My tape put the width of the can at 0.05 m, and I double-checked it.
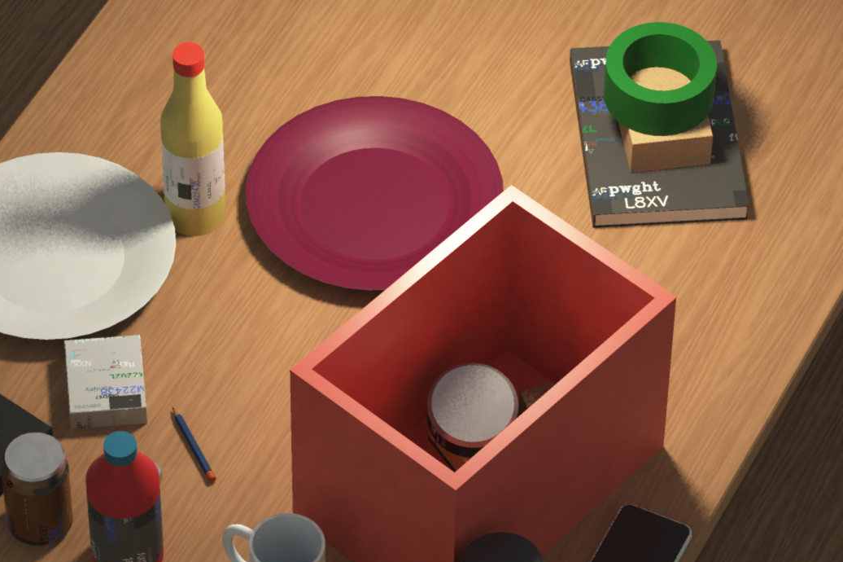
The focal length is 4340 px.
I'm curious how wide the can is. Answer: 0.05 m
